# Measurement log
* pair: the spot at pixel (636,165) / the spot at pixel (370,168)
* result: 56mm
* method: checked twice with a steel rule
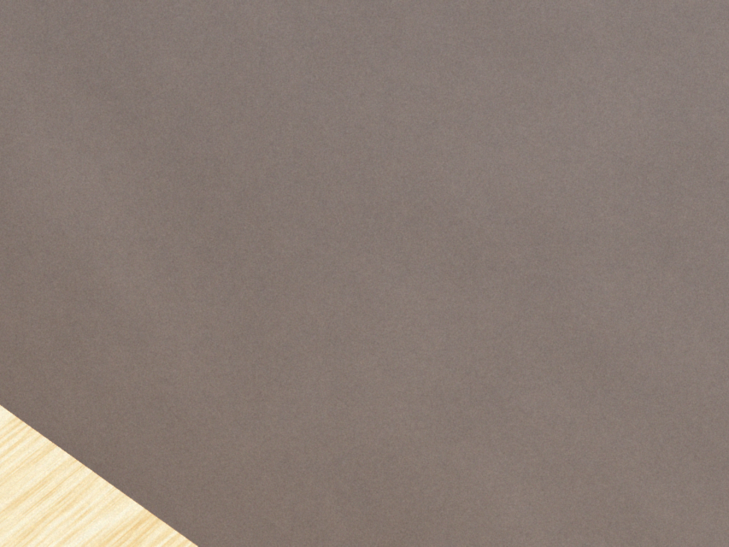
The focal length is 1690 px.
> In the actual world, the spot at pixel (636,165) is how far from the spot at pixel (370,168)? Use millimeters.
56
